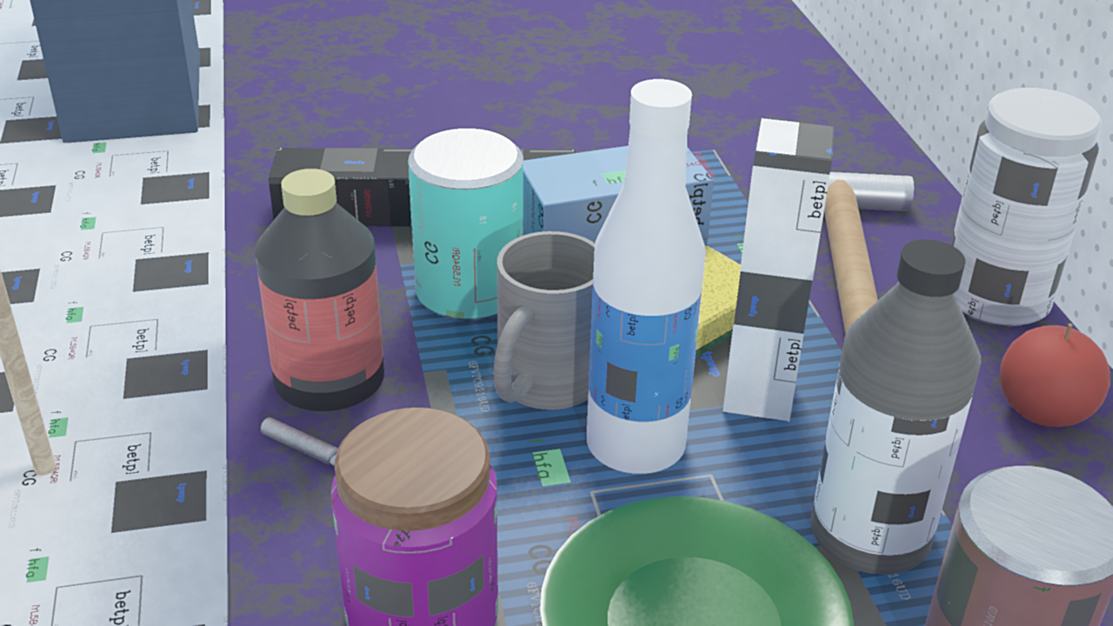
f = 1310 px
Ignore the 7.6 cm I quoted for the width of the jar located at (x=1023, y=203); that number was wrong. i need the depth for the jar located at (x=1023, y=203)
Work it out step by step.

True size ~ 7.3 cm
Opposite edges: (964, 193), (1078, 221)
Apparent size = sqrt((1078 - 964)**2 + (221 - 193)**2) = 117 px
Distance from the camera = focal length * true size / apparent size = 1310 * 7.3 / 117 = 81.7 cm
